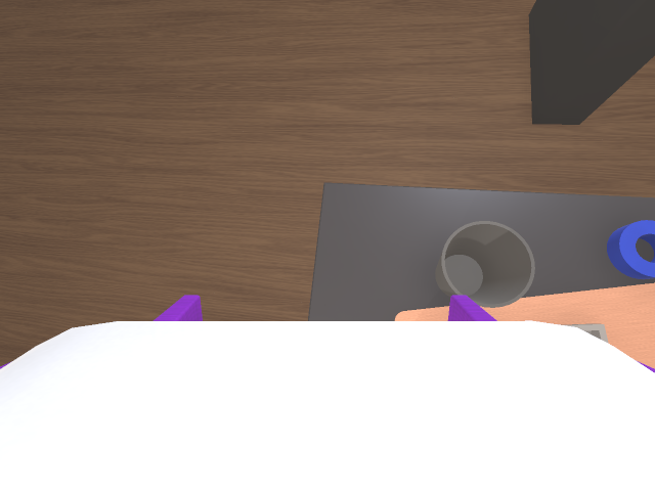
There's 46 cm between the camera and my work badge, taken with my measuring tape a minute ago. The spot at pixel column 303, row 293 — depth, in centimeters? 129
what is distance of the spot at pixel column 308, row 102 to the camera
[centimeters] 149
